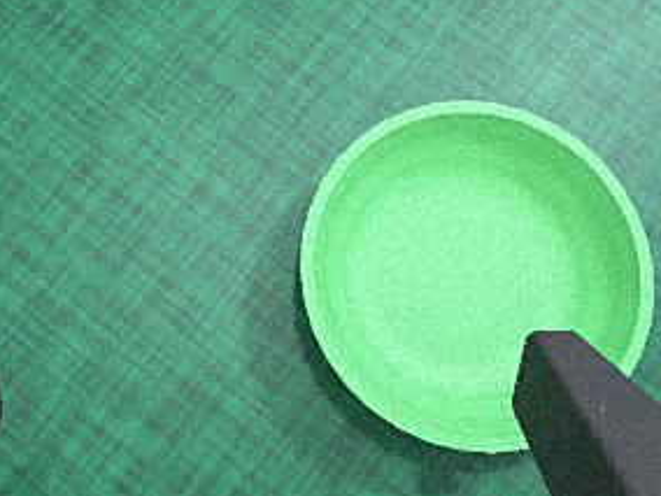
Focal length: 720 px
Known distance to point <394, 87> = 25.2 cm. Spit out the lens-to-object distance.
25.2 cm
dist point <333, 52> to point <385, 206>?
5.9 cm
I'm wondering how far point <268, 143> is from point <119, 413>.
10 cm
